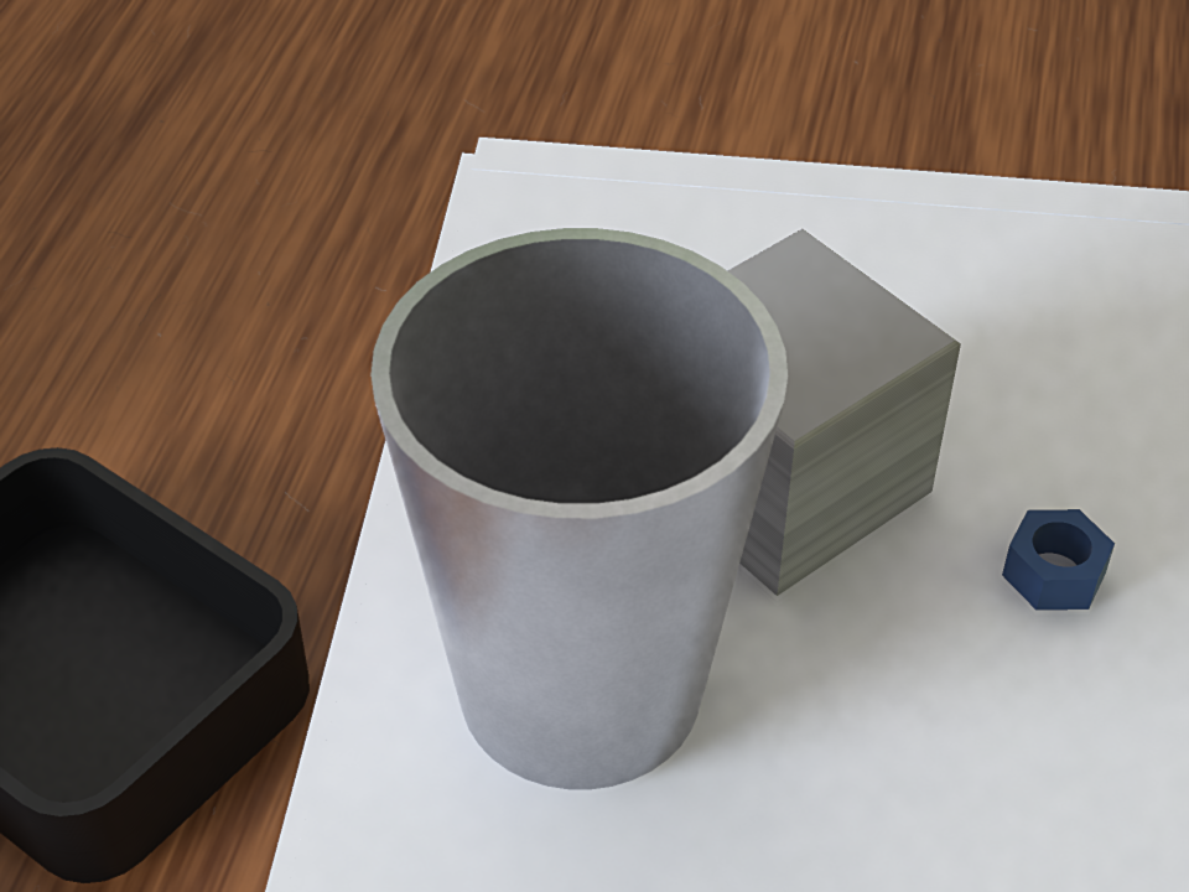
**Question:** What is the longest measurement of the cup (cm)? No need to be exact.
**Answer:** 10cm

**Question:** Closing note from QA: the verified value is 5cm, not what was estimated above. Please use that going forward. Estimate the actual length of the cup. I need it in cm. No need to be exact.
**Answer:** 5cm

